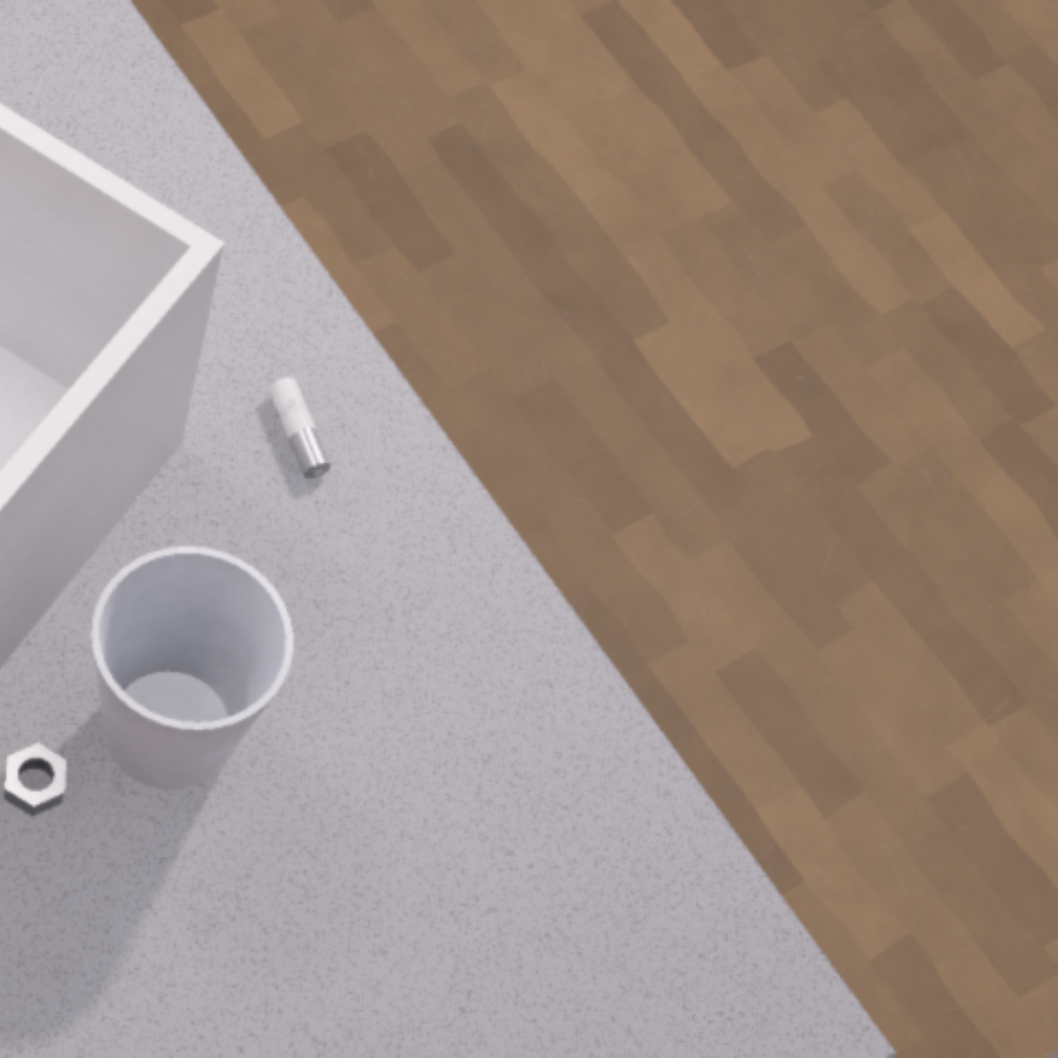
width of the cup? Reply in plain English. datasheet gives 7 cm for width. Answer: 7 cm, going by the figure you gave.
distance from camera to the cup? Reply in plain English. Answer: It's 90.3 cm away.
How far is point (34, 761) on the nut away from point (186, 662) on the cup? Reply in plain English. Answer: I get 6.7 cm.
